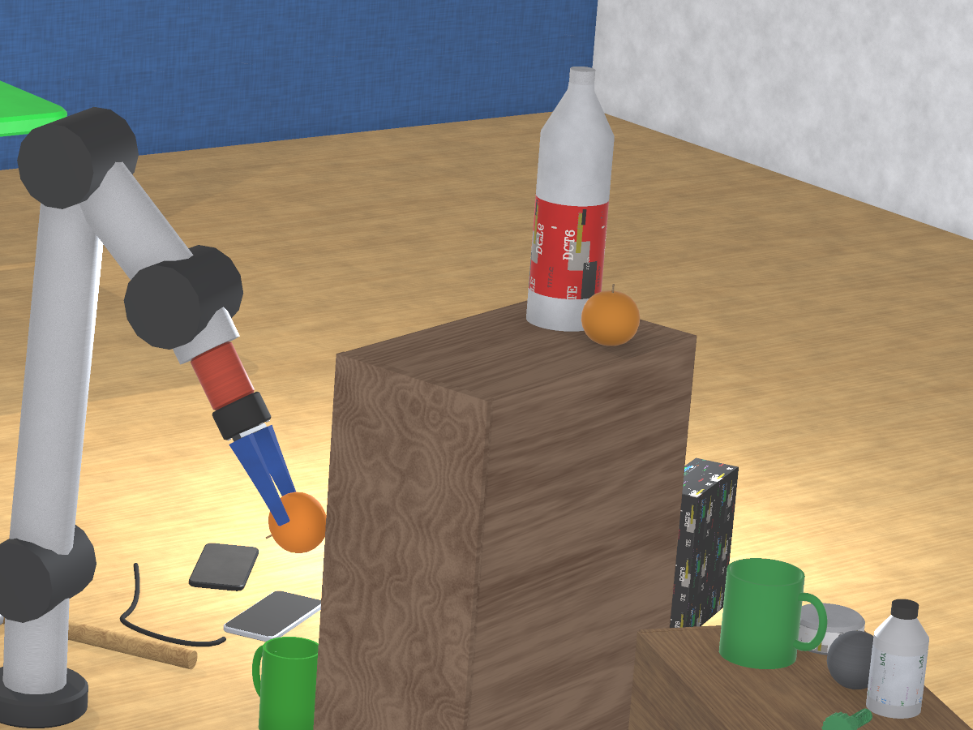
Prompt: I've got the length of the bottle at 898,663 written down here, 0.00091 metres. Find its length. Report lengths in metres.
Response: 0.00091 metres can't be right. It looks like about 0.13 metres.

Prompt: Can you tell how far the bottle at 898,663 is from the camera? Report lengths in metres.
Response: 3.73 metres

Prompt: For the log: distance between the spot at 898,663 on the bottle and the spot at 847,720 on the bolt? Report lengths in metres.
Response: 0.12 metres

